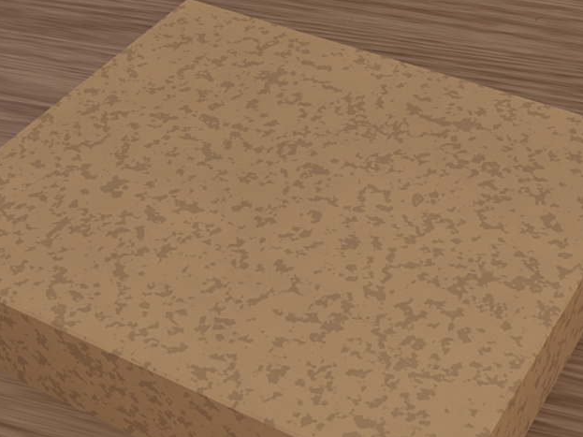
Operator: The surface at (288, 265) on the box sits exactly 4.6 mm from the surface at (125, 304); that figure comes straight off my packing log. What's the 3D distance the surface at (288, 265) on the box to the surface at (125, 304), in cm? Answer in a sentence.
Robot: That 4.6 mm doesn't fit this picture. I'd estimate 4.6 cm.
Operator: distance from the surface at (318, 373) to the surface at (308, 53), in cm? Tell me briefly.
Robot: Around 14.8 cm.
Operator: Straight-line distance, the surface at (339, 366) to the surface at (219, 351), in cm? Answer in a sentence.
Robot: That's roughly 3.2 cm.
